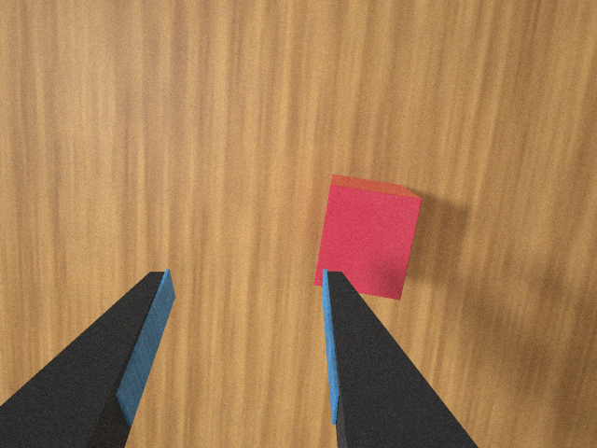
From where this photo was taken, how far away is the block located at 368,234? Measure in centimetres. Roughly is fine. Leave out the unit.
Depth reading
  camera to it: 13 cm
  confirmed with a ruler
13
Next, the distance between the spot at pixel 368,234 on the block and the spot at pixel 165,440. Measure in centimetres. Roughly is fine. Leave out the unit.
15
